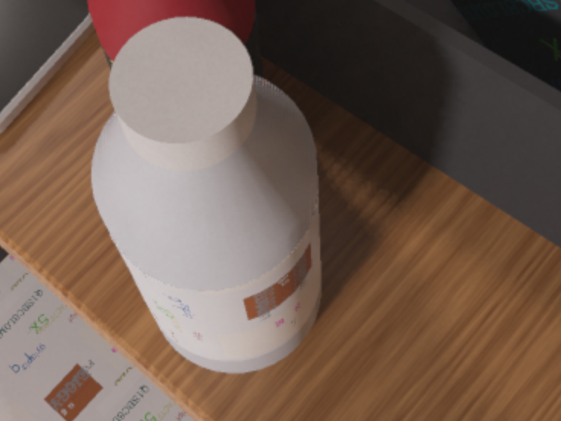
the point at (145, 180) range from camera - 23 centimetres
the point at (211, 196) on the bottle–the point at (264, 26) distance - 13.8 centimetres
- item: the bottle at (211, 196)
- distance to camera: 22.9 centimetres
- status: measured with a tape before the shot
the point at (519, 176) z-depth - 32.1 centimetres
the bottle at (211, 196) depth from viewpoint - 22.9 centimetres
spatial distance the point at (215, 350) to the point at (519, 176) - 10.5 centimetres
